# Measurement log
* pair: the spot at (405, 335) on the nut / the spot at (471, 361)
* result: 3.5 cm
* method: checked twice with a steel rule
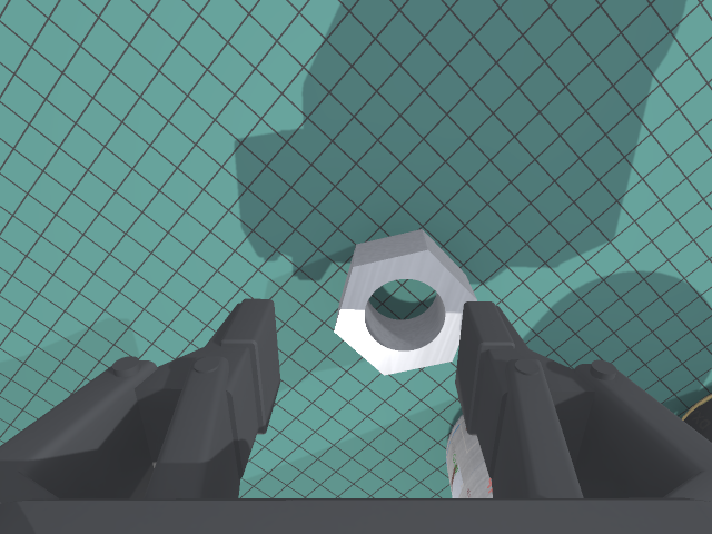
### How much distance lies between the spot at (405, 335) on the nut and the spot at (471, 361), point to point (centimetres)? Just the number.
3.5

